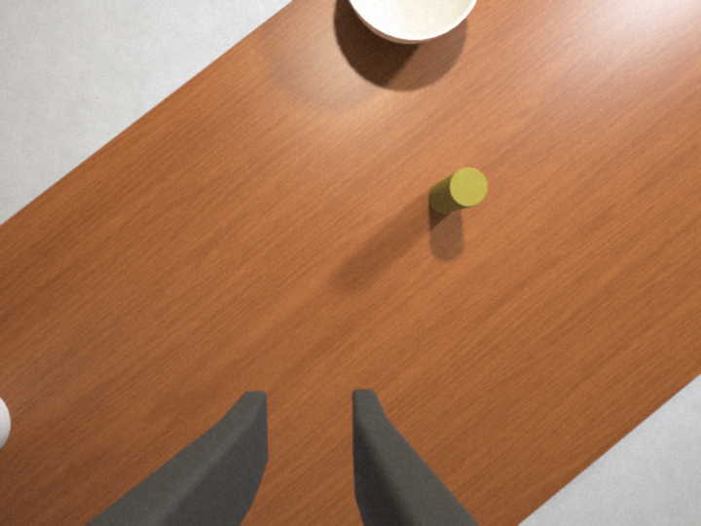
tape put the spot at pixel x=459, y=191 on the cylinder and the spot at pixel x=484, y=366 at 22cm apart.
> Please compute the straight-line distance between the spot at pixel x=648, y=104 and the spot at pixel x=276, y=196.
The vector from the spot at pixel x=648, y=104 to the spot at pixel x=276, y=196 has a length of 45.8cm.
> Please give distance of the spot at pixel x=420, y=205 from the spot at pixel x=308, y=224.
Measured in 3D, the distance from the spot at pixel x=420, y=205 to the spot at pixel x=308, y=224 is 13.2cm.
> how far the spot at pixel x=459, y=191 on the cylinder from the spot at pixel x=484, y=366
The direct distance between the spot at pixel x=459, y=191 on the cylinder and the spot at pixel x=484, y=366 works out to 22cm.
